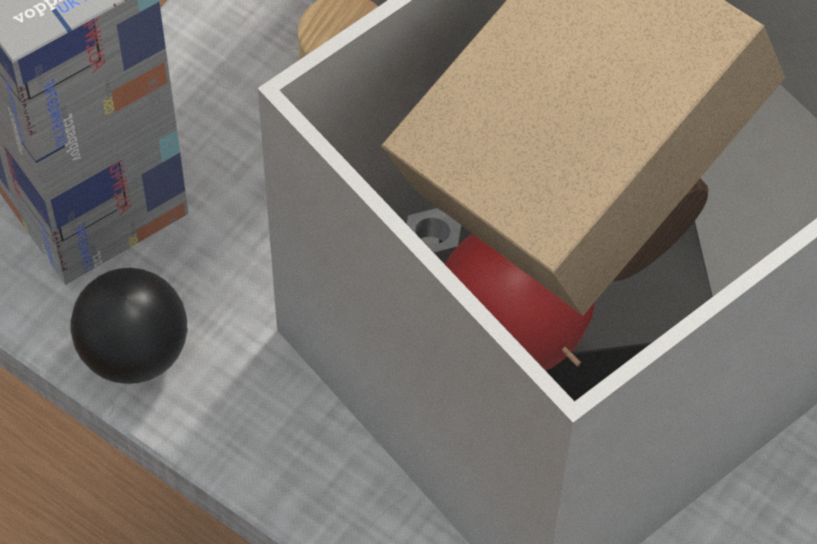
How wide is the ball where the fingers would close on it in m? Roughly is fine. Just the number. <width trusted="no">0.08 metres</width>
0.06
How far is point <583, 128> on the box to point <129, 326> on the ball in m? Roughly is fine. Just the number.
0.27
